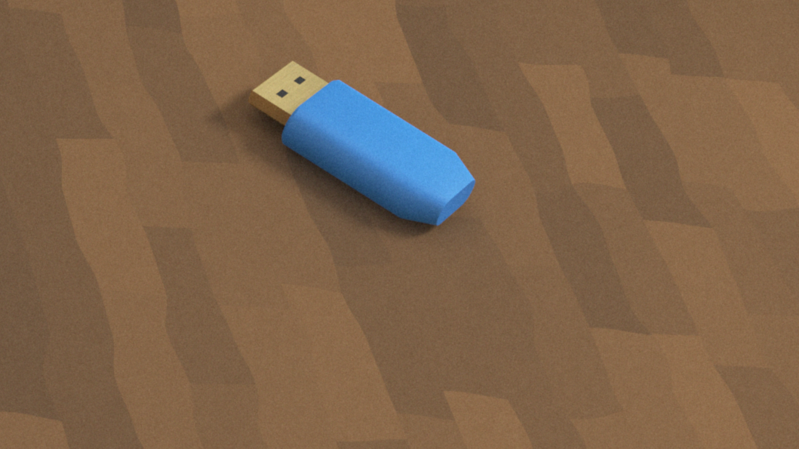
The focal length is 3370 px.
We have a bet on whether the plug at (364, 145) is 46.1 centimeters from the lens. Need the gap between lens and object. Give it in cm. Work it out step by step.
Actual size ≈ 4.2 cm
Endpoints: (263, 82), (460, 205)
Size in the image = √((460 − 263)² + (205 − 82)²) = 232 px
Depth = focal length × actual size / size in the image = 3370 × 4.2 / 232 = 61.0 cm
